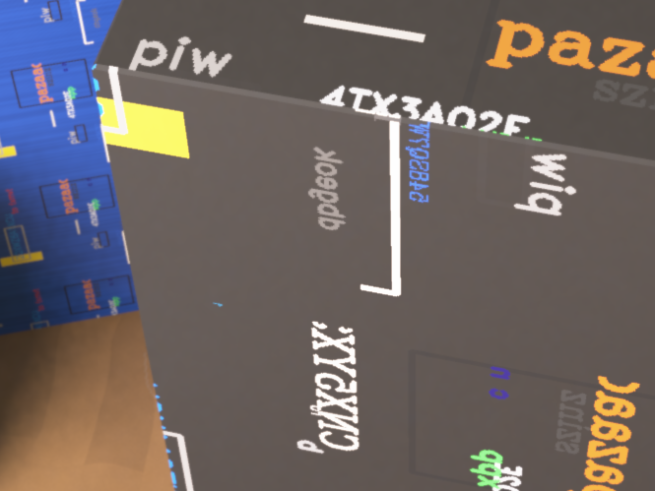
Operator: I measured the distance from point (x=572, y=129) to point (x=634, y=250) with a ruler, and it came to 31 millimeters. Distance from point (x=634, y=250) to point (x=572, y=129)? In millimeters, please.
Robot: The answer is 31 millimeters.
